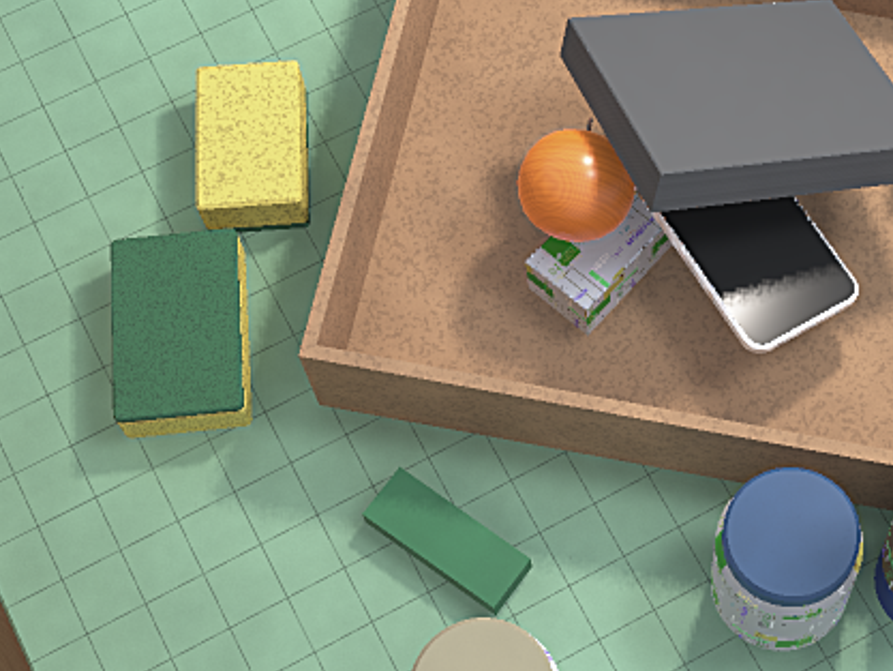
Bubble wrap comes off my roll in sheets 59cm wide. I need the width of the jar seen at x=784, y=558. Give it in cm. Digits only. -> 7
